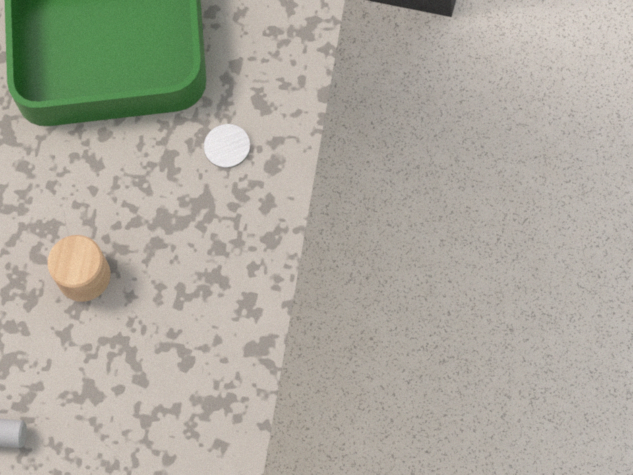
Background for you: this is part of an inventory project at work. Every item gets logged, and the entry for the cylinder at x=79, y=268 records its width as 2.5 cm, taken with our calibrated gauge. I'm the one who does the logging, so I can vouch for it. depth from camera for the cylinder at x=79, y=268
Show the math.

Actual span = 2.5 cm, as given
Edge pixels: (55, 282), (102, 253)
Span in the image = √((102 - 55)² + (282 - 253)²) = 55 px
Focal length ≈ 1880 px
Depth = focal length · actual span / span in the image = 1880 · 2.5 / 55 = 85.5 cm
